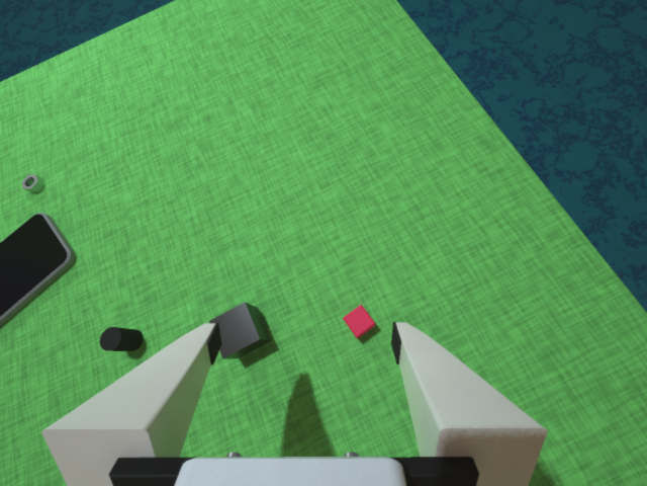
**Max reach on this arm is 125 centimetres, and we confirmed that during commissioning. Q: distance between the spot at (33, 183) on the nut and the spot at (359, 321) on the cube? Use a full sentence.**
Measured point to point, the spot at (33, 183) on the nut and the spot at (359, 321) on the cube are 35 centimetres apart.

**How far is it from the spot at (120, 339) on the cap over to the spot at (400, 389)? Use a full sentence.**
The 3D distance between the spot at (120, 339) on the cap and the spot at (400, 389) comes to 21 centimetres.

